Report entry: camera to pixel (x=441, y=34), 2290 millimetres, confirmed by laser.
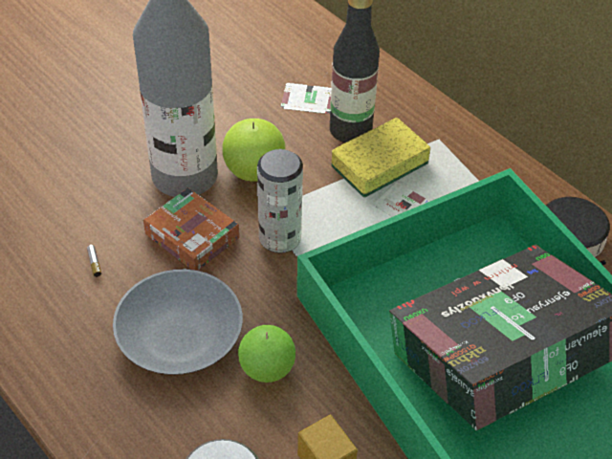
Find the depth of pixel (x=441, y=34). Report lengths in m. 2.29 m
